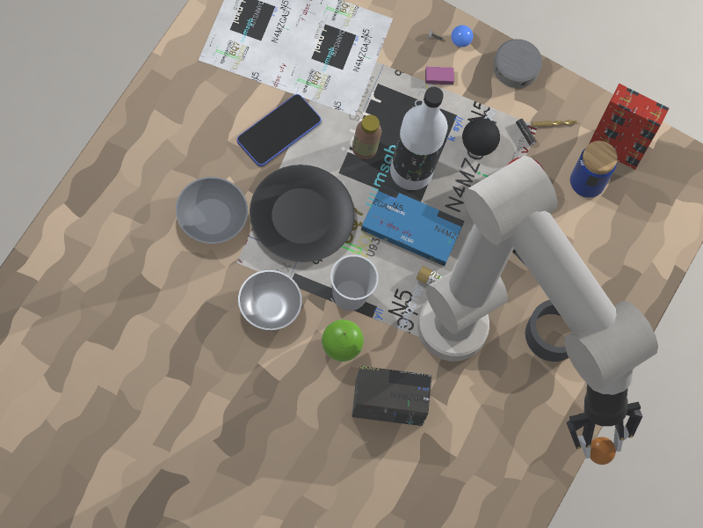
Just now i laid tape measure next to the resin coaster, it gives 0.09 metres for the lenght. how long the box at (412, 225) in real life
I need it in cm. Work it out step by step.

Depth ≈ 330.2 cm
Opposite edges: (370, 207), (453, 243)
Size in the image = sqrt((453 - 370)^2 + (243 - 207)^2) = 90 px
Focal length ≈ 1910 px
Real size = depth * size in the image / focal length = 330.2 * 90 / 1910 = 15.6 cm
